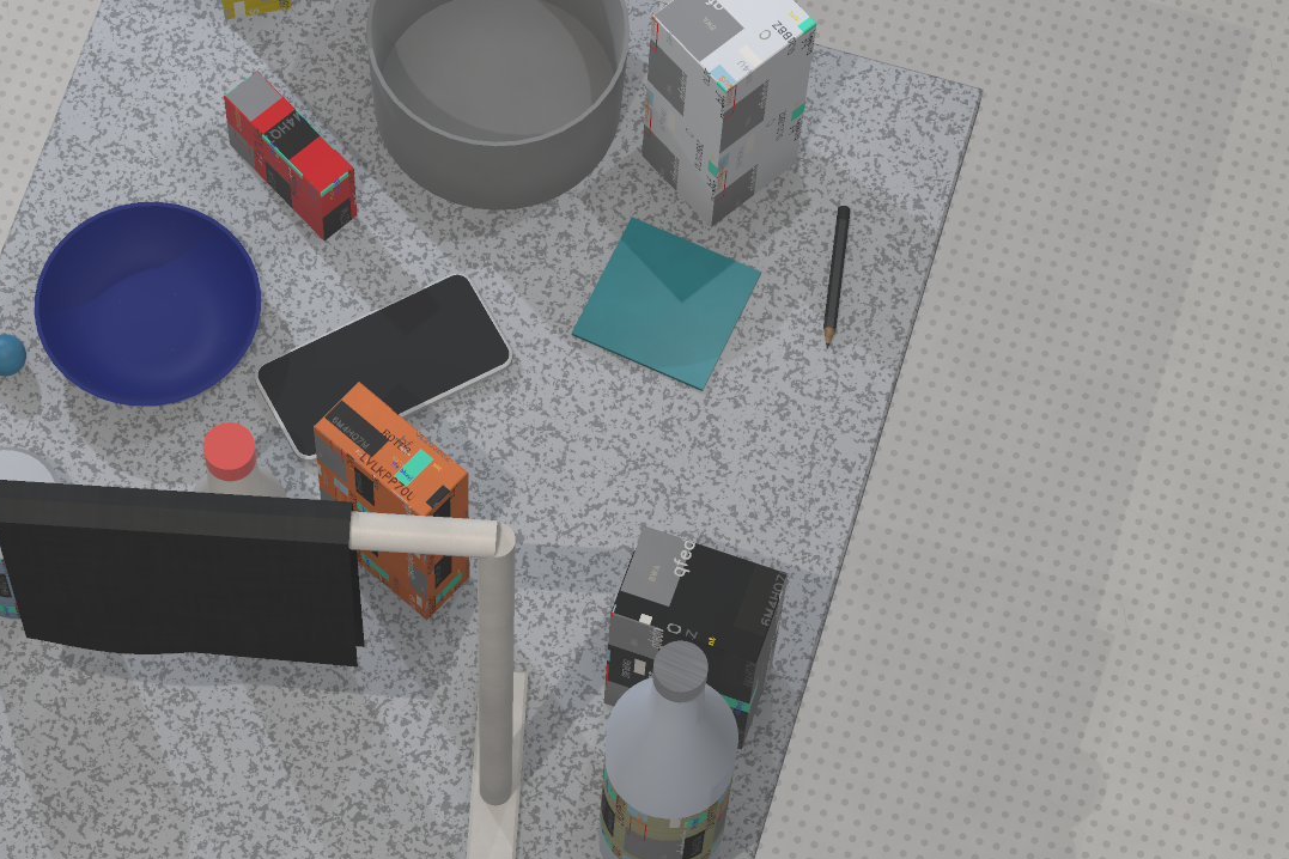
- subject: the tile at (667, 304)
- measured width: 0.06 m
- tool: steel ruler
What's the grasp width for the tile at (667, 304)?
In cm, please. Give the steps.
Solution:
True size: about 6.0 cm (given)
No estimate is needed, so the answer is 6.0 cm.
